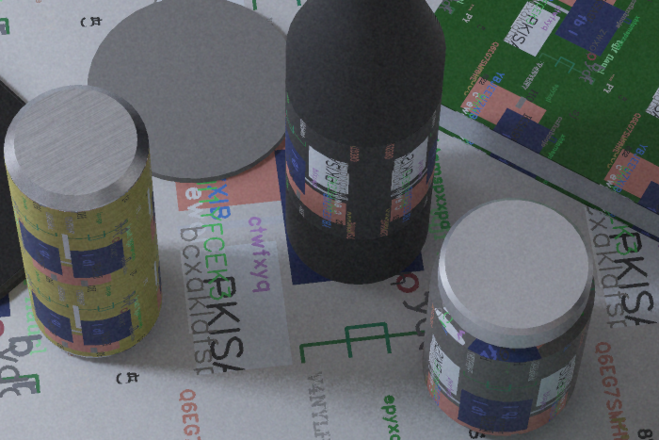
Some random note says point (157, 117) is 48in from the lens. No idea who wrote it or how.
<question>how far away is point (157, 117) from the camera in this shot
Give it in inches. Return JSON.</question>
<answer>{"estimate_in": 45.5}</answer>
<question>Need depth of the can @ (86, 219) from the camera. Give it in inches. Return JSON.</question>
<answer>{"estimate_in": 39.3}</answer>
